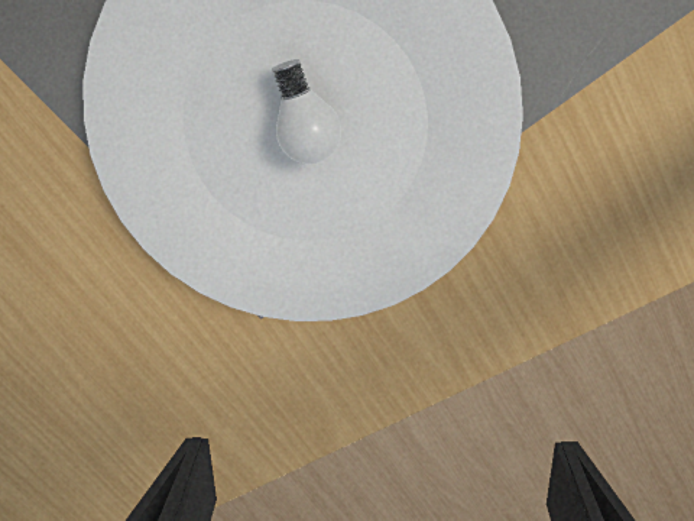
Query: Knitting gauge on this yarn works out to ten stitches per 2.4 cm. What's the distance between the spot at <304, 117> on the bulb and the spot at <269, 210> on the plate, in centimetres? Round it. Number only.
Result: 8
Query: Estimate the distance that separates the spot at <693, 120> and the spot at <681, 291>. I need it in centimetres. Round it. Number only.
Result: 99
